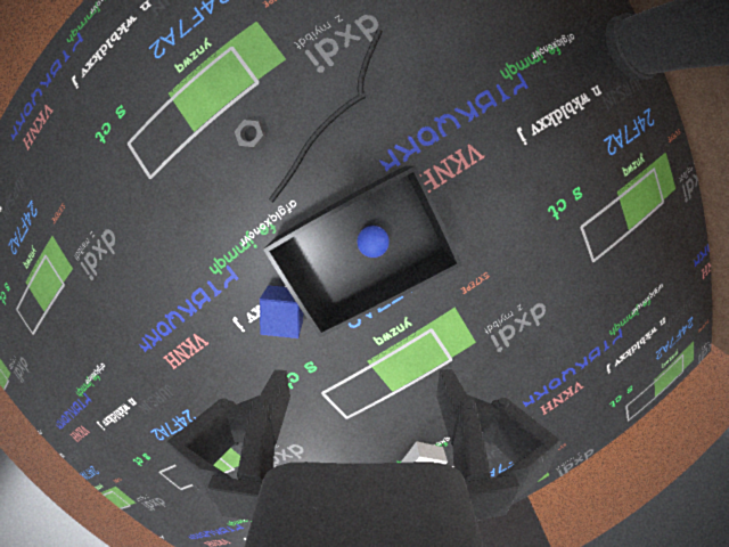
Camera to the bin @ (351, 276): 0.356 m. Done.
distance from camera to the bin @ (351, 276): 0.356 m
